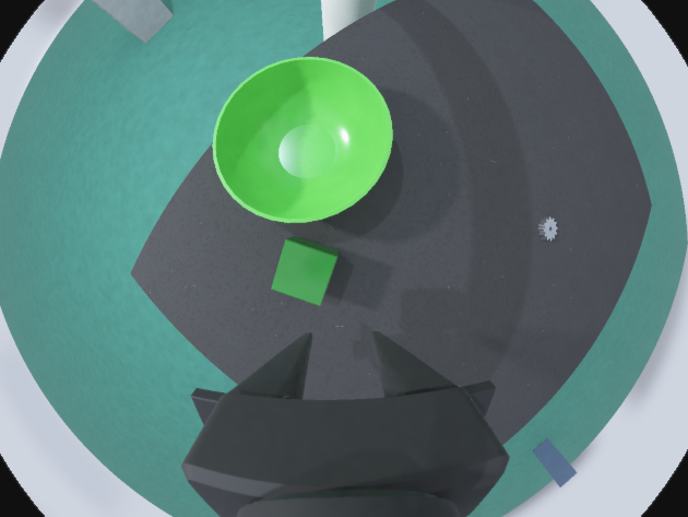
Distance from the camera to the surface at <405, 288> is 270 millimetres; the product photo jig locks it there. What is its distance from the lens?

270 millimetres.

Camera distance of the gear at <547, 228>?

252 millimetres.

